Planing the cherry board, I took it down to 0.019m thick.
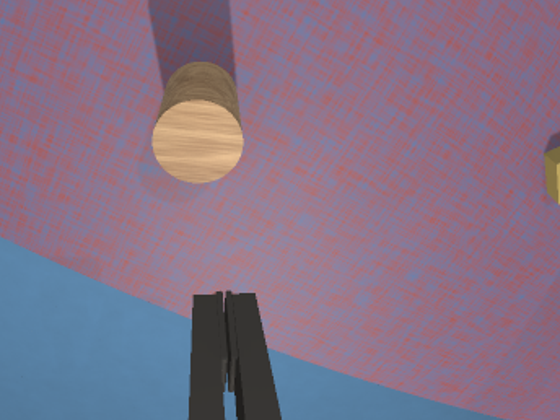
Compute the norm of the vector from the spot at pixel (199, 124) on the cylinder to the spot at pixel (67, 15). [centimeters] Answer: 11.4
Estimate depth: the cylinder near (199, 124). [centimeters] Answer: 24
